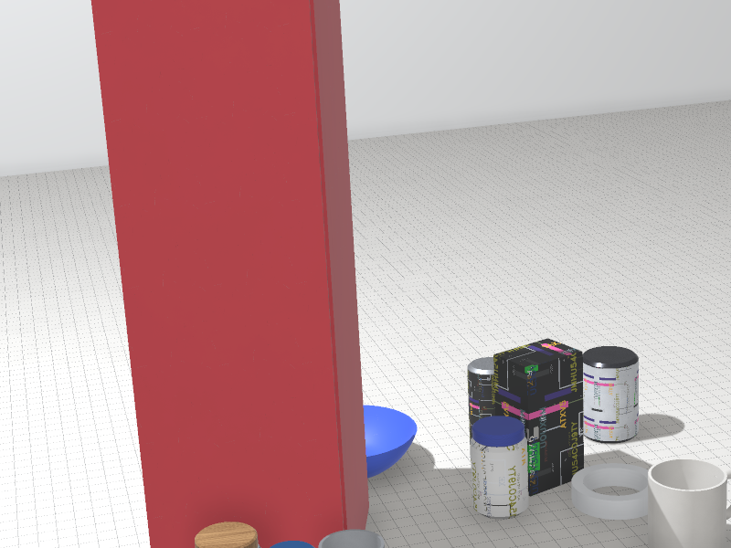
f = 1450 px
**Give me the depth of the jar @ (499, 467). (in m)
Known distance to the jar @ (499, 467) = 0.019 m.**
0.019 m can't be right. It looks like about 1.66 m.

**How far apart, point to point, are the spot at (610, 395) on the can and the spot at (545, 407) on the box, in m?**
0.16 m.

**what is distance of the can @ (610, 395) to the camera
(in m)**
1.85 m.

